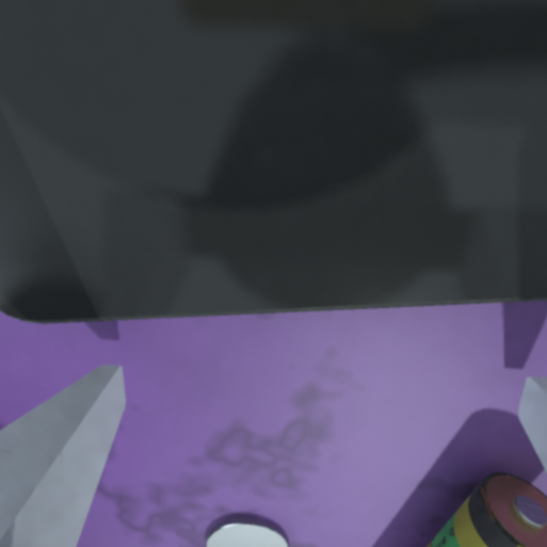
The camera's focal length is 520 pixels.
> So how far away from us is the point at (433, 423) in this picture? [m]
Its depth is about 0.114 m.
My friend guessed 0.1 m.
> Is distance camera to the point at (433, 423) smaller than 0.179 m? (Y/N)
Y.
